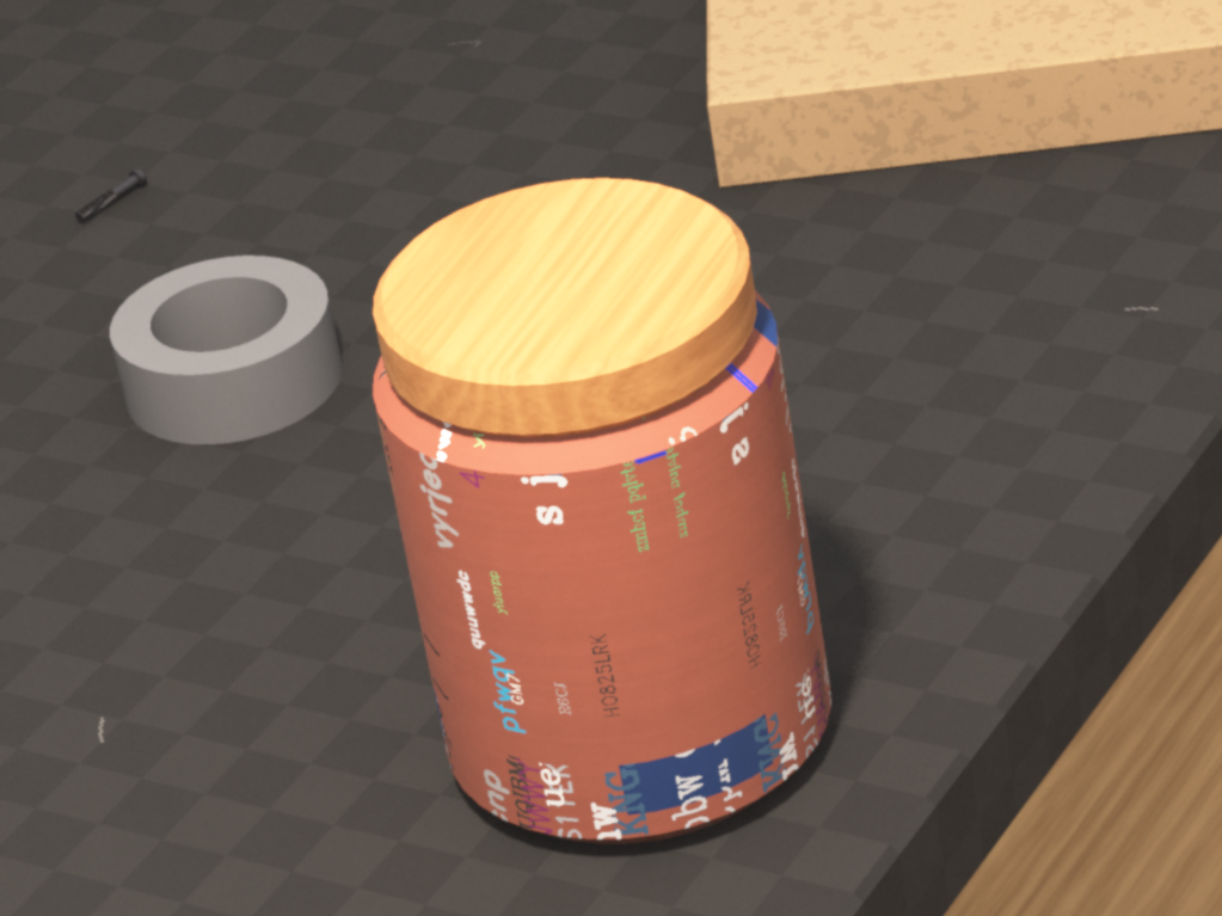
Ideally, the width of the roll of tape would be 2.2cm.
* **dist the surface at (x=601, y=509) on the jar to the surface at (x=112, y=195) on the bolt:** 32.7cm.
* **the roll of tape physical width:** 5cm.
